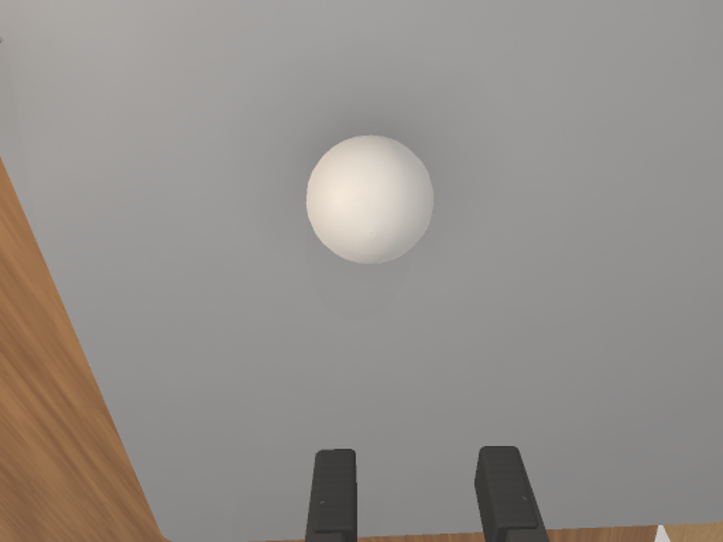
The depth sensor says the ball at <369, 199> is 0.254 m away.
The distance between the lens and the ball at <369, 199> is 0.254 m.
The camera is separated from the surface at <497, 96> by 0.289 m.
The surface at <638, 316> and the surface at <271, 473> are 0.31 m apart.
